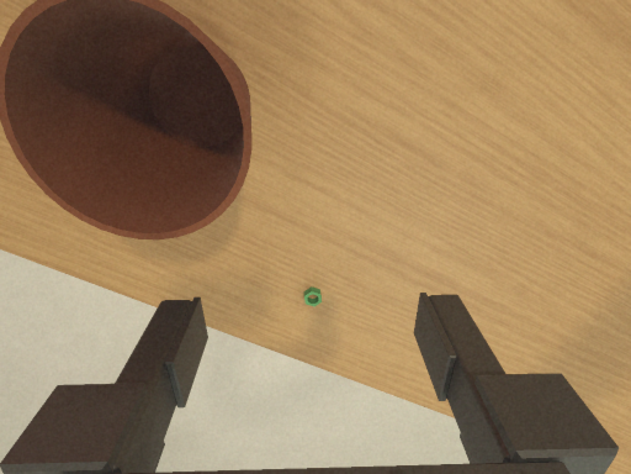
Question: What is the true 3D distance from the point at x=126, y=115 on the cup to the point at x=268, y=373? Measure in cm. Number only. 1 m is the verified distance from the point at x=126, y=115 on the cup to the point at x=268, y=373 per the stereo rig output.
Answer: 100

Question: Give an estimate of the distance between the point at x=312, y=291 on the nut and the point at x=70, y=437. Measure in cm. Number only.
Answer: 16.6

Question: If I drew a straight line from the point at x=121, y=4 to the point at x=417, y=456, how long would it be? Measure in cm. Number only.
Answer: 147.4

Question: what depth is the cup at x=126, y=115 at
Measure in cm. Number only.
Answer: 15.4

